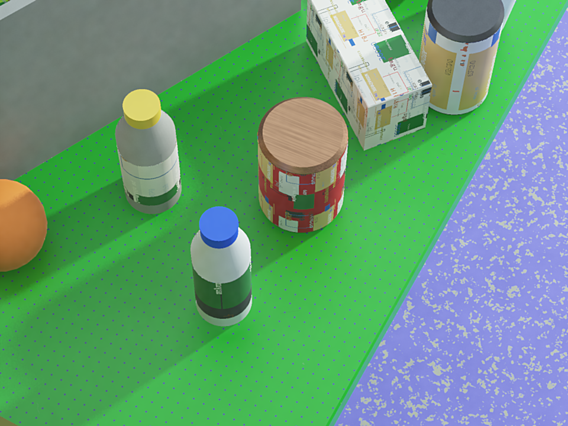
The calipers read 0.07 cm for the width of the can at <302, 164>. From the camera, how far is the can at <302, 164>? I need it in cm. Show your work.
0.07 cm can't be right, so I'll go by the picture.
Real size ≈ 7.2 cm
Edges: (258, 165), (345, 165)
Size in the image = 345 − 258 = 87 px
Focal length ≈ 1550 px
Distance = focal length × real size ÷ size in the image = 1550 × 7.2 ÷ 87 = 128.3 cm
